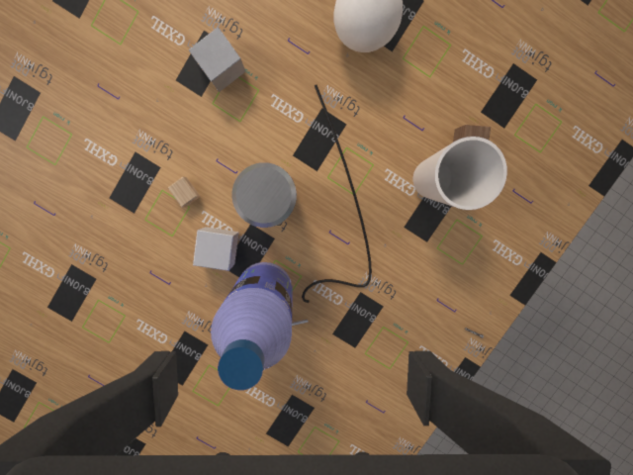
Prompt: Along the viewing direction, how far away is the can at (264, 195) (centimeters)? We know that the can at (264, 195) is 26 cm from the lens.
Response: 26 cm.

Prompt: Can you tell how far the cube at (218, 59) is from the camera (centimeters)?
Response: 33 cm.

